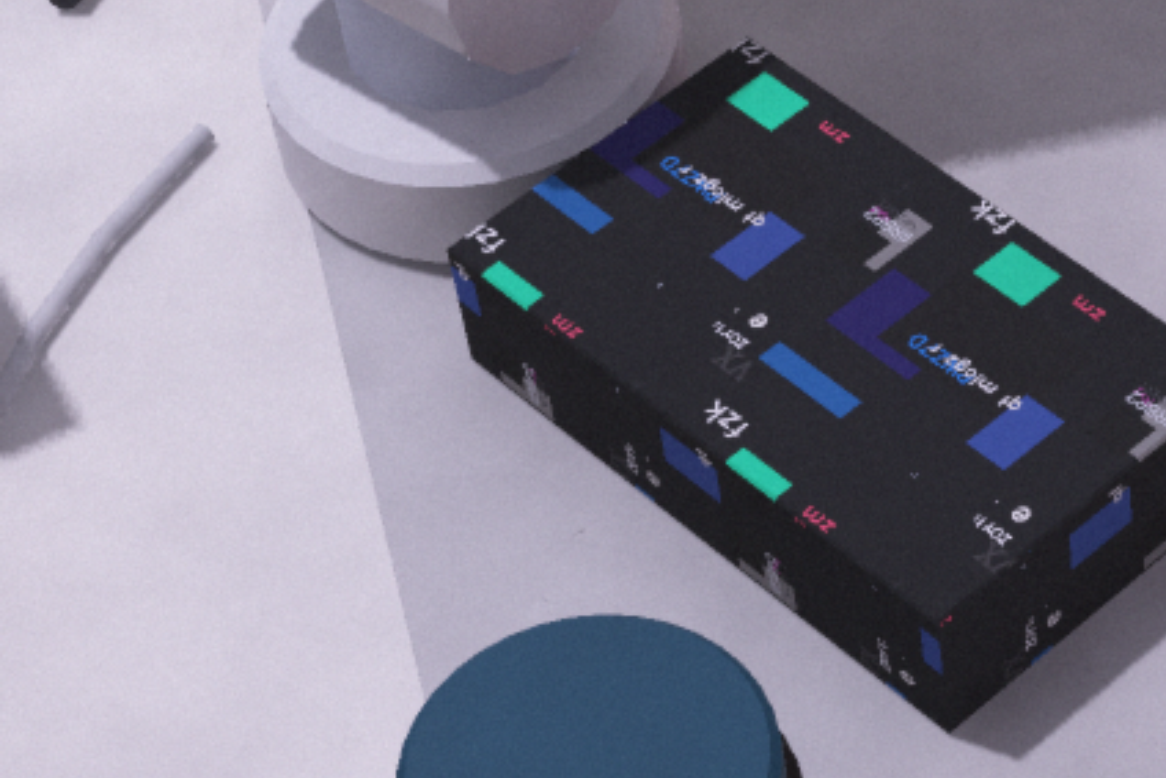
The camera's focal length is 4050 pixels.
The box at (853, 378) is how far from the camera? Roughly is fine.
Estimated at 93 cm.
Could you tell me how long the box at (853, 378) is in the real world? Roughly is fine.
That's around 17 cm.
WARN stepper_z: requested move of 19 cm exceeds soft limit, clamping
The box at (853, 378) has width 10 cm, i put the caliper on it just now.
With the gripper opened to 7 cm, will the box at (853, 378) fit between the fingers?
no
